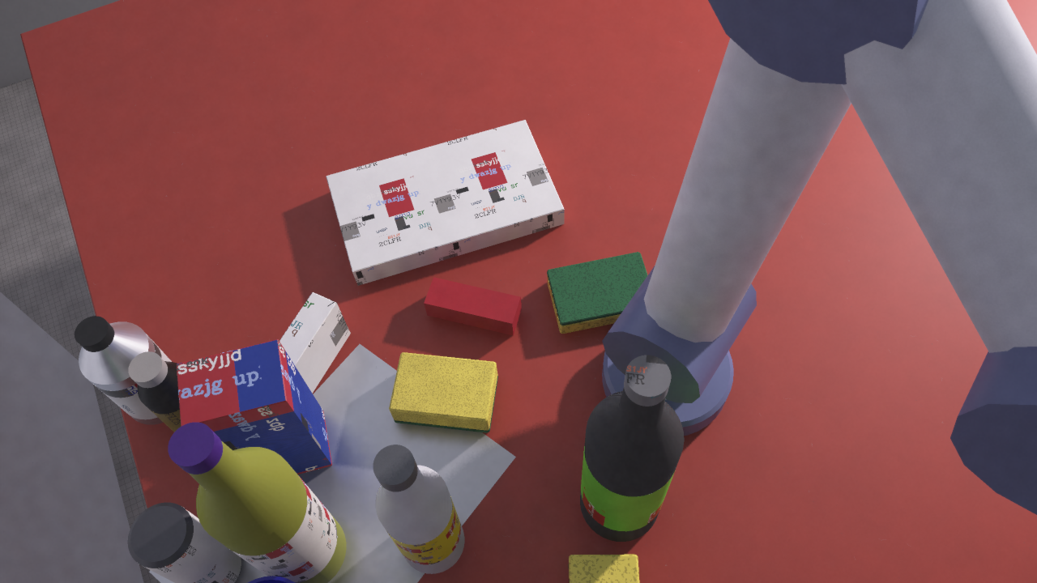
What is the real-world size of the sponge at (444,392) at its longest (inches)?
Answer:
4
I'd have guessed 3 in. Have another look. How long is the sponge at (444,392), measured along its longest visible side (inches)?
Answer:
4
